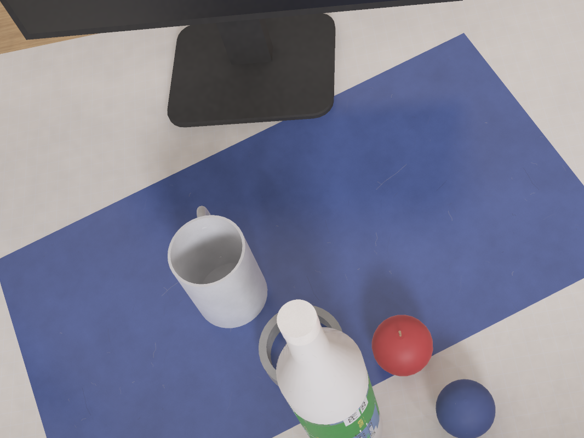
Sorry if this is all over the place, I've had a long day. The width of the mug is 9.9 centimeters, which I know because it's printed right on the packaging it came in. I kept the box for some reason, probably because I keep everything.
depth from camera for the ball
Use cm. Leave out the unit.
100.7

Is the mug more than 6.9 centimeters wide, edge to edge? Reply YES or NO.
YES.

